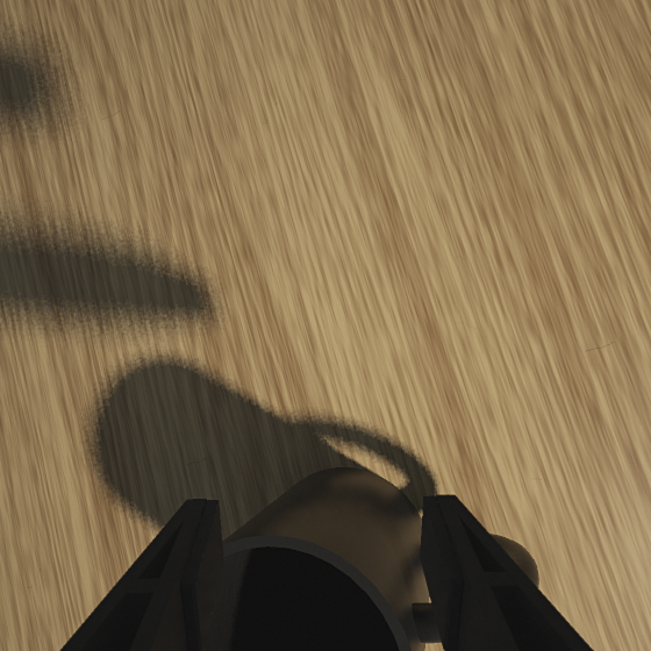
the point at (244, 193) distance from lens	25 centimetres
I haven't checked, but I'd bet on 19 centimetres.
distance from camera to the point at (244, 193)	25 centimetres
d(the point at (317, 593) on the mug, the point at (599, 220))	20 centimetres
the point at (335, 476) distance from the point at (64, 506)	15 centimetres
